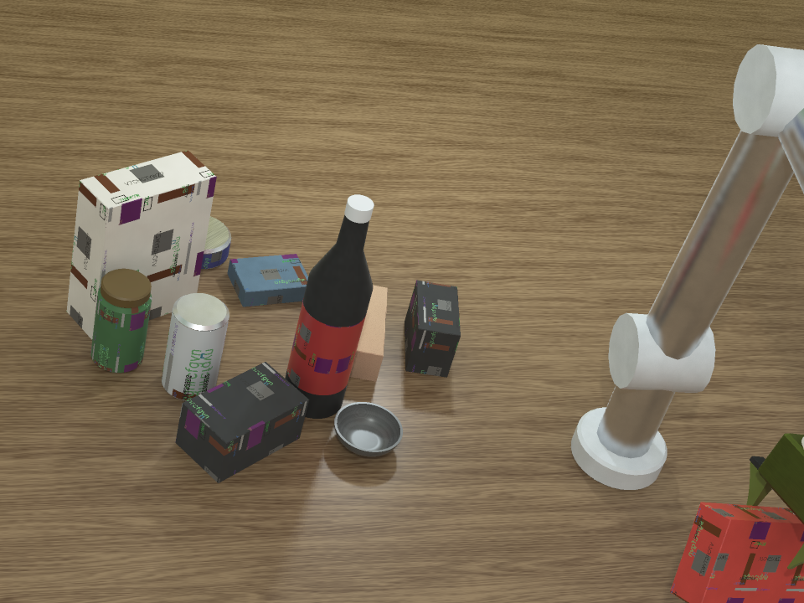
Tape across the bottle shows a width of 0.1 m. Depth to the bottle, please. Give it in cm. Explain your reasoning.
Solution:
Actual size: about 10.0 cm (as stated)
Opposite edges: (303, 299), (366, 313)
Apparent size = sqrt((366 - 303)^2 + (313 - 299)^2) = 65 px
Focal length: about 1460 px
Depth = focal length * actual size / apparent size = 1460 * 10.0 / 65 = 224.6 cm
